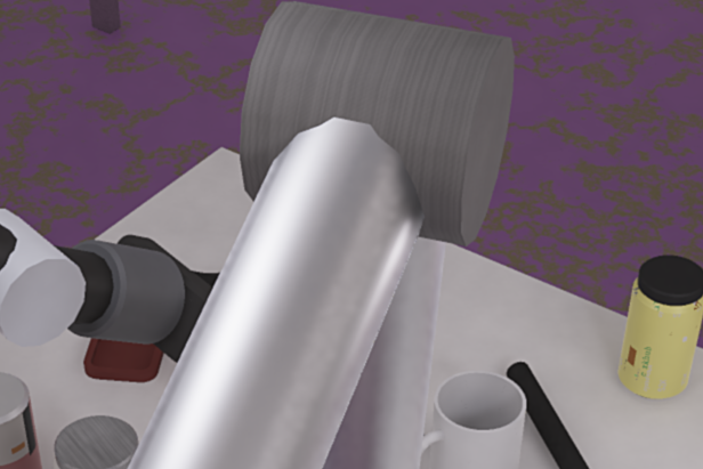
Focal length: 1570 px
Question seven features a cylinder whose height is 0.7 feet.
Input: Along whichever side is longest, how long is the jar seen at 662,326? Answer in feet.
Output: 0.5 feet
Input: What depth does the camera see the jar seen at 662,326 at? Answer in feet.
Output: 5 feet
